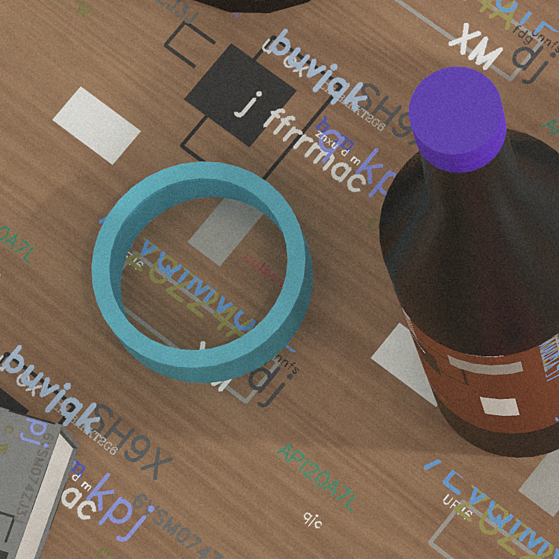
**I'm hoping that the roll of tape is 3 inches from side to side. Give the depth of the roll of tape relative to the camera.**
About 48 inches

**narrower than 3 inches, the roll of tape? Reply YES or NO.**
NO

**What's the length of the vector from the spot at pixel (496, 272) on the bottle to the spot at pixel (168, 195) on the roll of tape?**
About 11 inches

